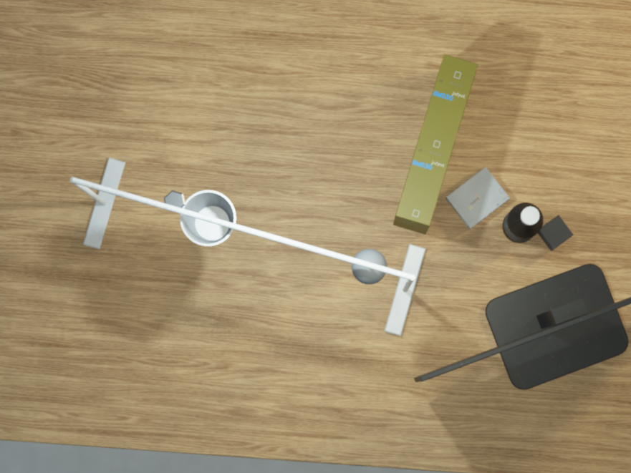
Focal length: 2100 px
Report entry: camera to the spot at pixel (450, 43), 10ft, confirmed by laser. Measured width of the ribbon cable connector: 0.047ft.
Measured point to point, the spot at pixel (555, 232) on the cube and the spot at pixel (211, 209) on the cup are 1.7ft apart.
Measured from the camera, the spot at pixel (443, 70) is 9.4ft away.
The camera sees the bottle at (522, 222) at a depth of 9.4ft.
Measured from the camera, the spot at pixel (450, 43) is 10ft away.
